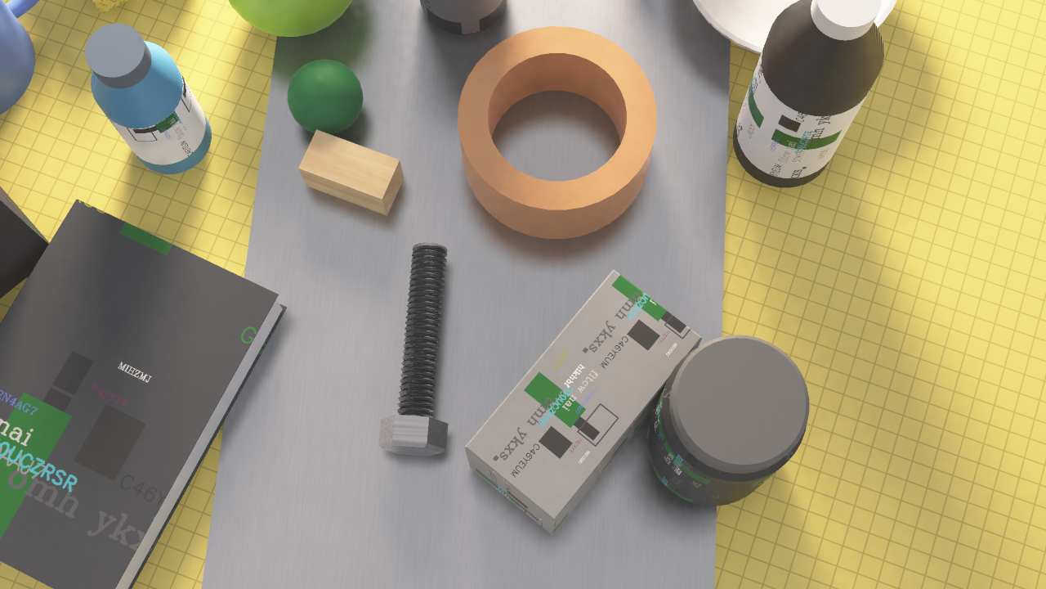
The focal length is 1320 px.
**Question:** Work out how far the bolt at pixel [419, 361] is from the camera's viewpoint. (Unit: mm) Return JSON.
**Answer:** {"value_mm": 705}

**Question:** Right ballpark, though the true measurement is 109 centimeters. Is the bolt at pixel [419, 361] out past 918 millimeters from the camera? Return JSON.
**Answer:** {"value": true}

